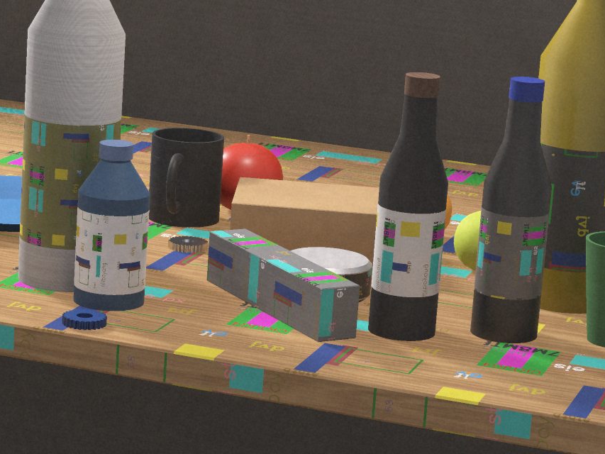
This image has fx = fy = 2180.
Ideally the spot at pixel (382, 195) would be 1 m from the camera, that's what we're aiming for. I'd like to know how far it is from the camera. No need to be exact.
1.9 m
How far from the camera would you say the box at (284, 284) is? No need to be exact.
1.9 m
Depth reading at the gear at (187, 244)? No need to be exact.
2.2 m
